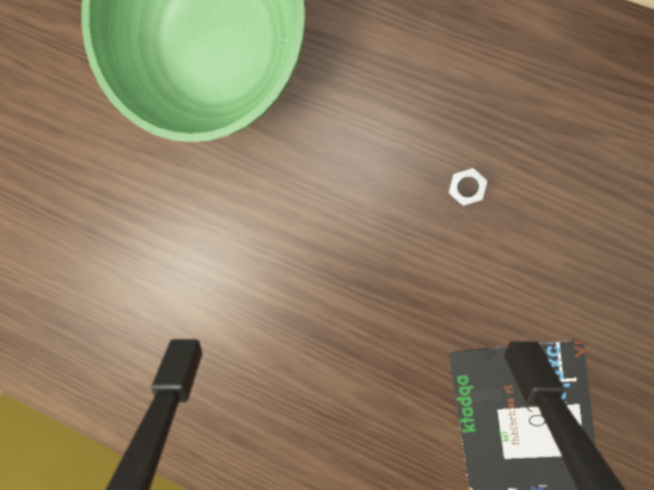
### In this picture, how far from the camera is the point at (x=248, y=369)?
19.1 cm or so.

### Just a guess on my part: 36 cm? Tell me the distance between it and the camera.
19.1 cm, roughly.

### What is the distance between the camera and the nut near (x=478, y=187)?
The camera is 15.4 cm from the nut near (x=478, y=187).

